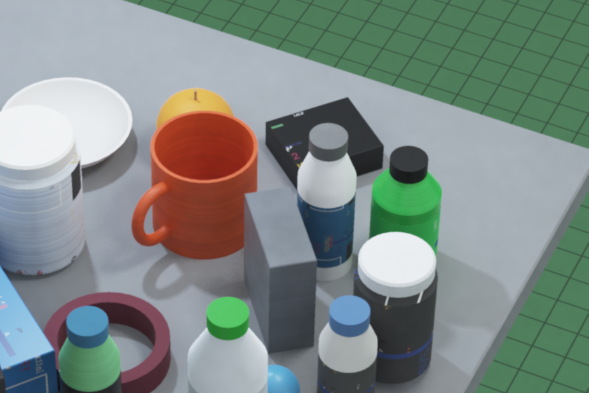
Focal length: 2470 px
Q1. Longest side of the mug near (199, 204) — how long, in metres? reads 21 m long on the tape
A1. I think there's been a mix-up: it looks like 0.12 m, not 21 m.

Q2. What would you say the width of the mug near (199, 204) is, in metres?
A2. ~0.08 m

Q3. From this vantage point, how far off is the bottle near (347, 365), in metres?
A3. ~1.81 m

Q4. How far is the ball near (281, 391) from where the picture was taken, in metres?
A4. ~1.85 m

